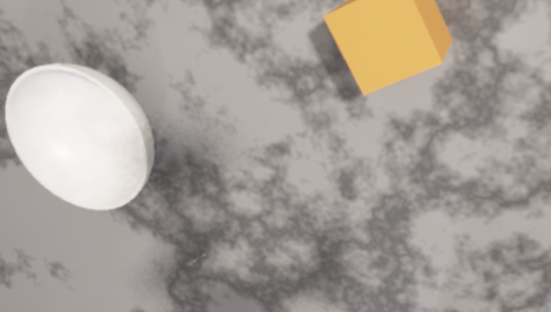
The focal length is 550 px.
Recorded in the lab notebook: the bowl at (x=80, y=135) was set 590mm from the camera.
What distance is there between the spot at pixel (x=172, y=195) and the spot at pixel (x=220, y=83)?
143mm.
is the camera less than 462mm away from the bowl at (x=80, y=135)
No.
